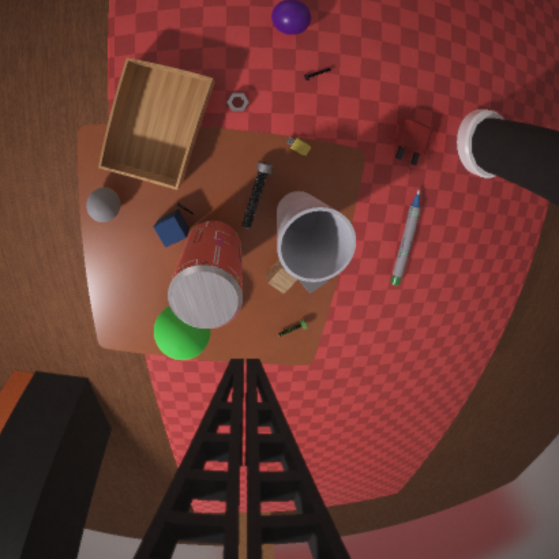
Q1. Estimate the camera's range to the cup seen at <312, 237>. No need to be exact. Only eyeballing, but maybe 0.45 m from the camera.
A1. 0.35 m

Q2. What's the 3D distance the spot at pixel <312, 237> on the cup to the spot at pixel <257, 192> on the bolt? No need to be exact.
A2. 0.08 m

